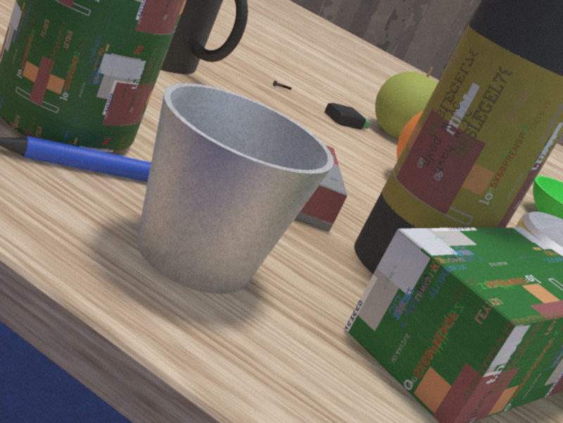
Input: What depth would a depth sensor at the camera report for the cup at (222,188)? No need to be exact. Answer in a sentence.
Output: In camera coordinates, the cup at (222,188) has a depth of 34 centimeters.
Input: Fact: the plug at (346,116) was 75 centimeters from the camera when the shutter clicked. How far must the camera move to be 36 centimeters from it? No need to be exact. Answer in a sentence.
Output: That would be 39 centimeters.
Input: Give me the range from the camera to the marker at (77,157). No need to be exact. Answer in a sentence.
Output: Measured from the camera, the marker at (77,157) is 44 centimeters away.
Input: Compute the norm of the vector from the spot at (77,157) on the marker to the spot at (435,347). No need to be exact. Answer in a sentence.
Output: Taking depth into account, the spot at (77,157) on the marker and the spot at (435,347) are 22 centimeters apart.
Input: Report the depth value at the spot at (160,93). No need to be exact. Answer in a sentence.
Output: In camera coordinates, the spot at (160,93) has a depth of 62 centimeters.
